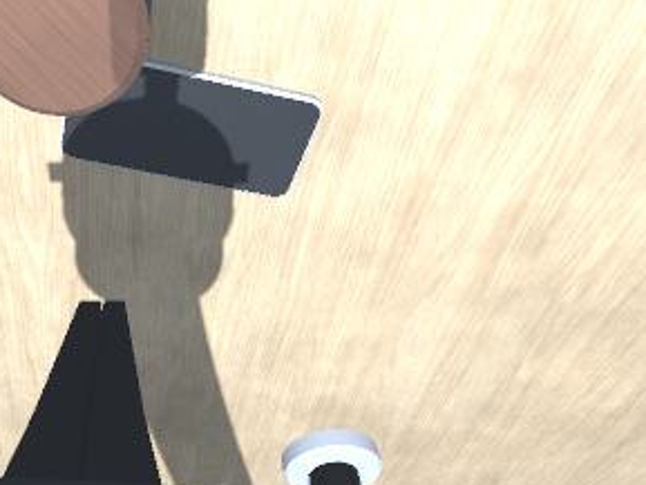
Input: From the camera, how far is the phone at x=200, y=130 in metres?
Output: 0.359
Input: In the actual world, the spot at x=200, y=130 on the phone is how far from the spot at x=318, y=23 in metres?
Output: 0.085
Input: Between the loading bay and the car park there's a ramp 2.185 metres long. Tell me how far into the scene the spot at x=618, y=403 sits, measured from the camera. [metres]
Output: 0.624
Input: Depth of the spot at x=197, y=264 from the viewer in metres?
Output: 0.435
